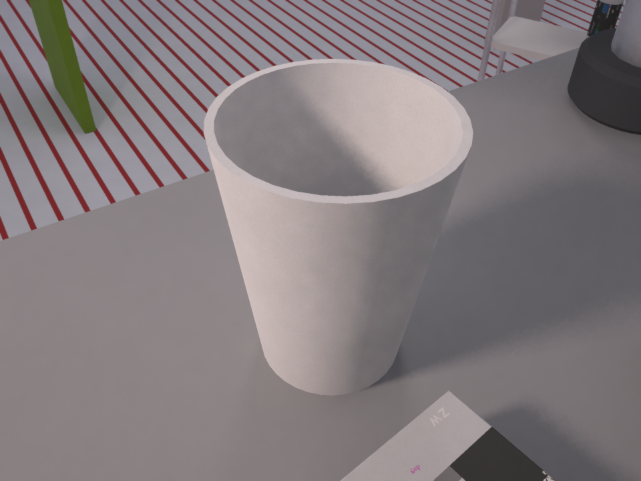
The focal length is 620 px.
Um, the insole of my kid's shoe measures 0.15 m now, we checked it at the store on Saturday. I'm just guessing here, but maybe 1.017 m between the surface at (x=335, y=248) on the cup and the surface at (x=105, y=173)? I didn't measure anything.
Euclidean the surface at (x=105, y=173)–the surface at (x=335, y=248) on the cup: 1.417 m
